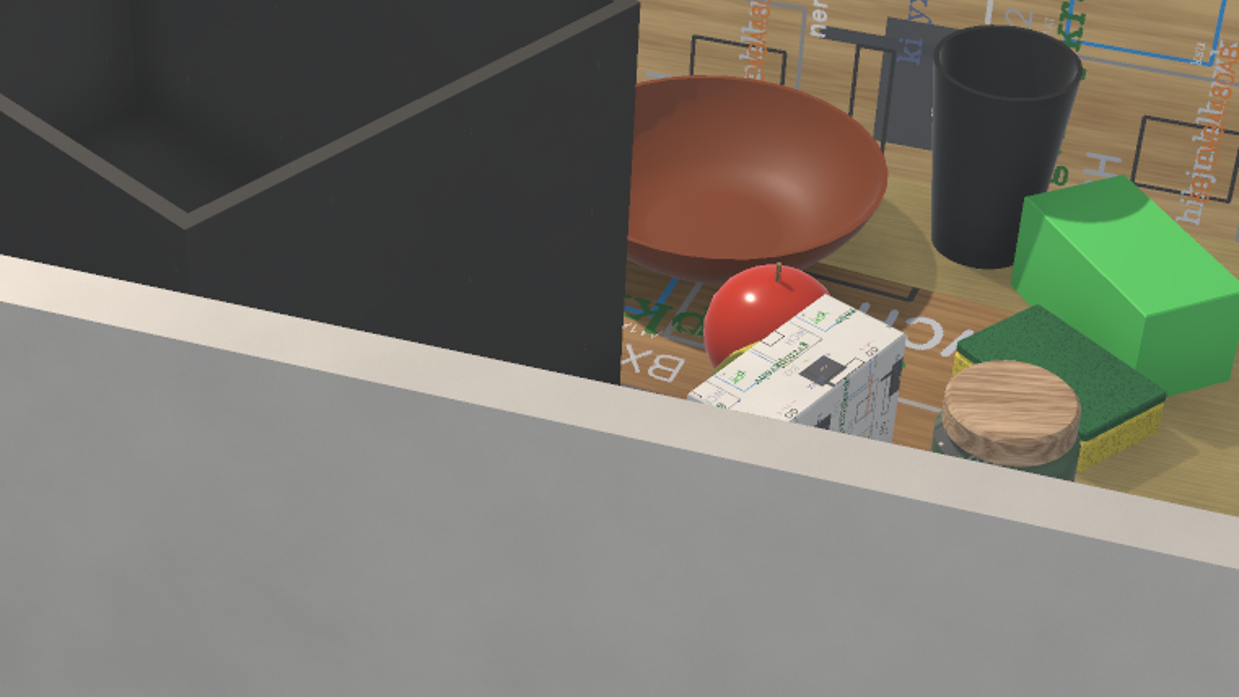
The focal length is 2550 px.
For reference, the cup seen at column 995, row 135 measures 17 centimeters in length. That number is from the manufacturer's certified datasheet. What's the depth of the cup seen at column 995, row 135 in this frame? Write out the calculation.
Physical size: about 17.0 cm (from the question)
Endpoints: (1004, 268), (1008, 27)
Apparent size = sqrt((1008 - 1004)^2 + (268 - 27)^2) = 241 px
Distance from the camera = focal length * physical size / apparent size = 2550 * 17.0 / 241 = 179.9 cm
